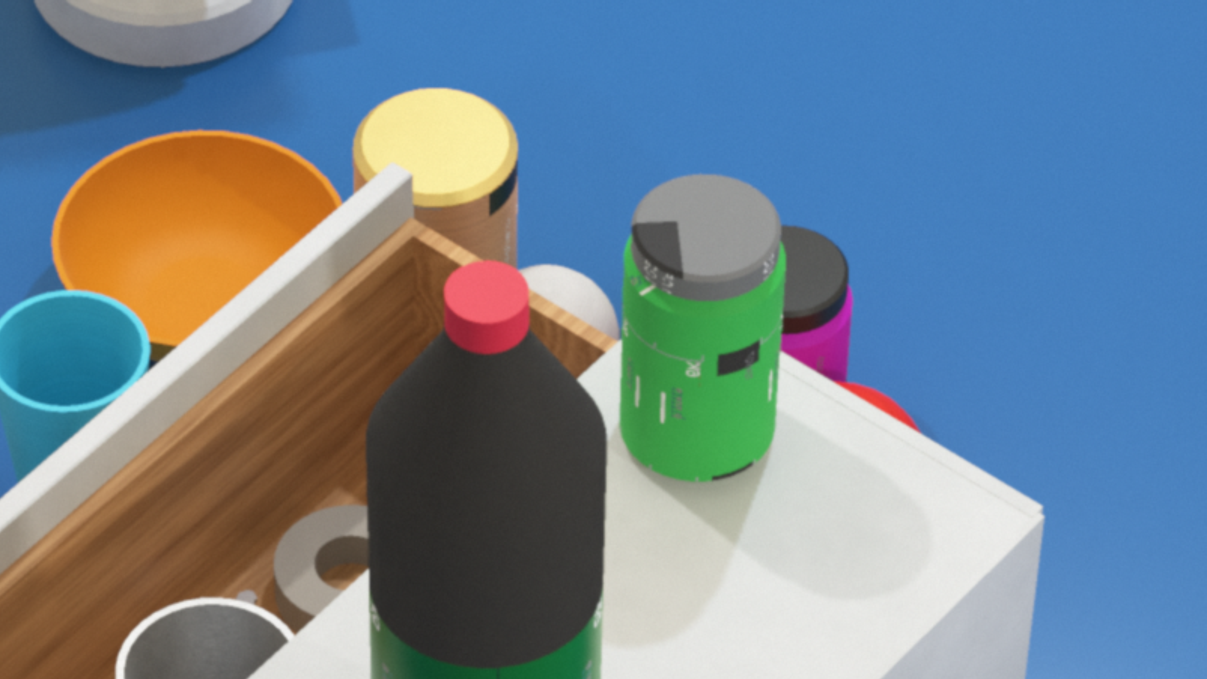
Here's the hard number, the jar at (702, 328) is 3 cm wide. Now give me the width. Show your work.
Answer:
Actual size = 3.0 cm (your figure)
No estimate is needed, so the answer is 3.0 cm.
